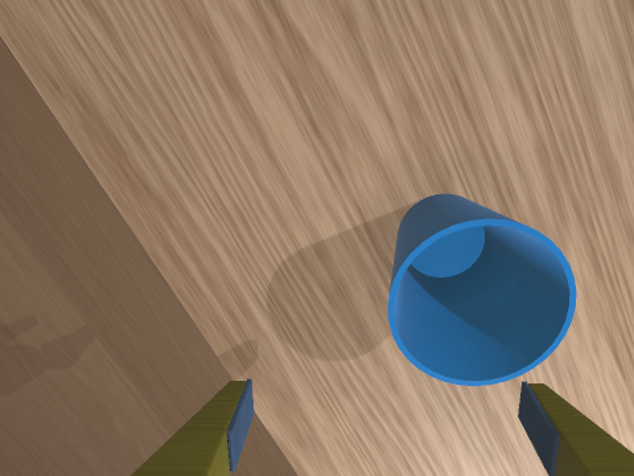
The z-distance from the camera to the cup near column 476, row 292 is 10.8 inches.
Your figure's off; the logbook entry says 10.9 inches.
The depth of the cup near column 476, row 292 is 10.9 inches.
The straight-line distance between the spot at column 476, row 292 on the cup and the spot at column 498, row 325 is 1.4 inches.
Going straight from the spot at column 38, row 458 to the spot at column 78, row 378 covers 12 inches.
